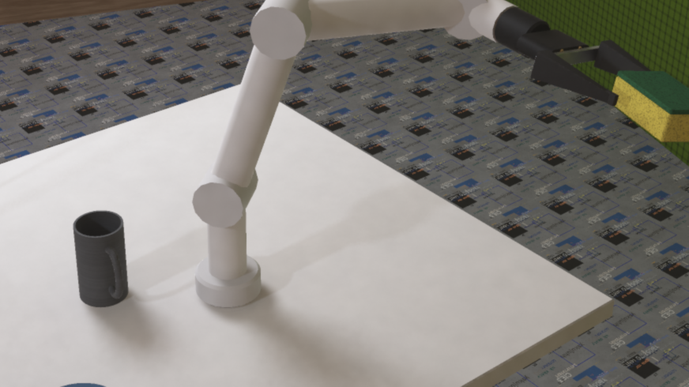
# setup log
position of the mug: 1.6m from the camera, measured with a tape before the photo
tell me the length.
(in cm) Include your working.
Depth = 160.0 cm, as given
Edge pixels: (97, 211), (105, 306)
Span in the image = sqrt((105 - 97)**2 + (306 - 211)**2) = 95 px
Focal length ~ 1190 px
True span = depth * span in the image / focal length = 160.0 * 95 / 1190 = 12.8 cm
